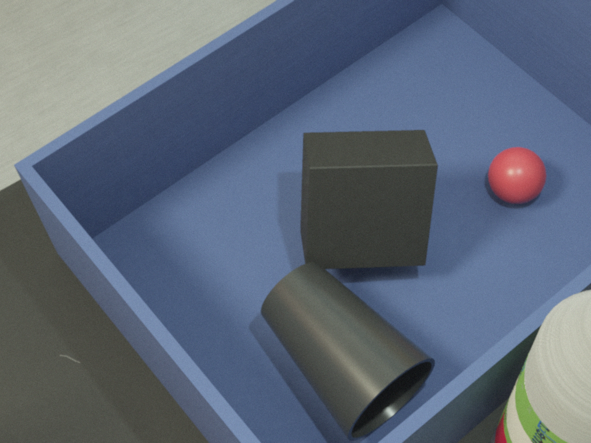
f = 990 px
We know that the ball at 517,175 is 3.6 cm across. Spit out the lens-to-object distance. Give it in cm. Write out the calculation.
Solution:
Actual size: about 3.6 cm (given)
Edge pixels: (488, 175), (545, 175)
Size in the image = 545 - 488 = 57 px
Distance = focal length * actual size / size in the image = 990 * 3.6 / 57 = 62.5 cm
